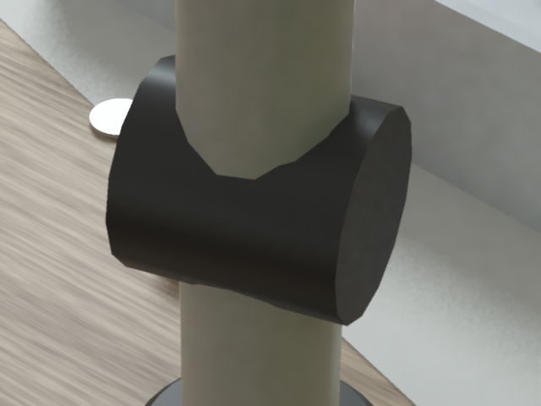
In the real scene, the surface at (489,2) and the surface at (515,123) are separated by 14.5 centimetres, point to point.
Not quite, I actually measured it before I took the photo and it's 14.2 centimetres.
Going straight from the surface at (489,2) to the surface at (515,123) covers 14.2 centimetres.
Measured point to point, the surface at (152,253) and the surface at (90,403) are 14.2 centimetres apart.
